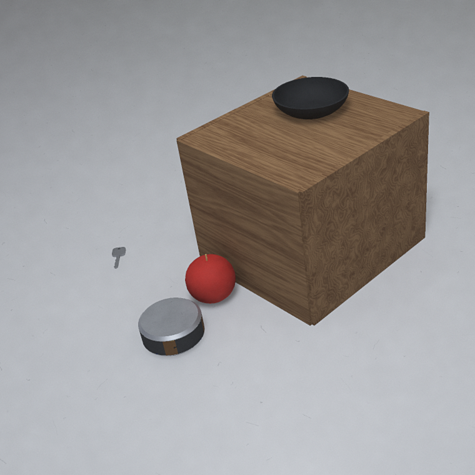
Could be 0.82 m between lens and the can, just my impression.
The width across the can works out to 0.08 m.
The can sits 0.91 m from the camera.
